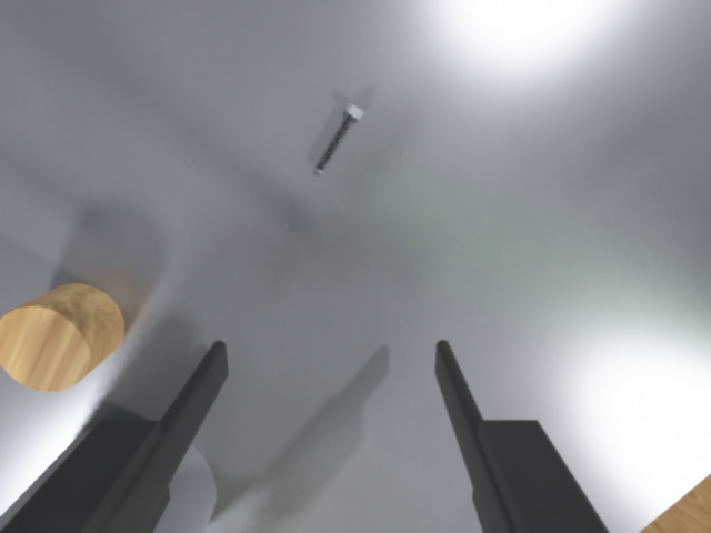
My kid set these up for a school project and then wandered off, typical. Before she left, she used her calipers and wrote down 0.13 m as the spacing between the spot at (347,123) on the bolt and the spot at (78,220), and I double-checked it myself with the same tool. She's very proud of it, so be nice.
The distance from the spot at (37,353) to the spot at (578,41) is 0.26 m.
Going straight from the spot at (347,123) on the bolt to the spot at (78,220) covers 0.13 m.
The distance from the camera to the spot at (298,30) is 0.18 m.
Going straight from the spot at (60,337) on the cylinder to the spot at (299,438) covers 0.12 m.
